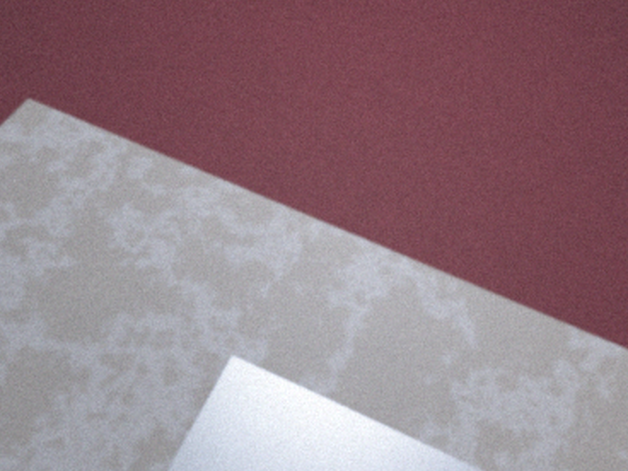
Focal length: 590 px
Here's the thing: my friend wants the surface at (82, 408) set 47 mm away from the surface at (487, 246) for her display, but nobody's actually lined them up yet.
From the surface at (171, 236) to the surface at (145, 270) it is 28 mm.
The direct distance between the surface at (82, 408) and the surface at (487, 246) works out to 1208 mm.
